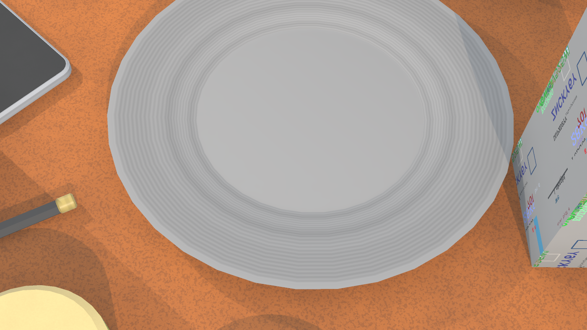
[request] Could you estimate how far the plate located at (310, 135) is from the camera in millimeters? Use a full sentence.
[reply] Seen from the camera, the plate located at (310, 135) lies at a depth of 435 millimeters.
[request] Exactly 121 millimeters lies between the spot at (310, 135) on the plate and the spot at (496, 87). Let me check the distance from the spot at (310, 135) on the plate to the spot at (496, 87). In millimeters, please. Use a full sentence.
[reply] The distance from the spot at (310, 135) on the plate to the spot at (496, 87) is 121 millimeters.
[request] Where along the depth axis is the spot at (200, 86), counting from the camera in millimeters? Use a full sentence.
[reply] The distance from the camera to the spot at (200, 86) is 455 millimeters.
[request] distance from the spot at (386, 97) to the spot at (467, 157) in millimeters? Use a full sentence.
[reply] The Euclidean distance from the spot at (386, 97) to the spot at (467, 157) measures 68 millimeters.
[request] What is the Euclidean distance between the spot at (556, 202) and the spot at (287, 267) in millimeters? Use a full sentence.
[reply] The 3D distance between the spot at (556, 202) and the spot at (287, 267) comes to 143 millimeters.
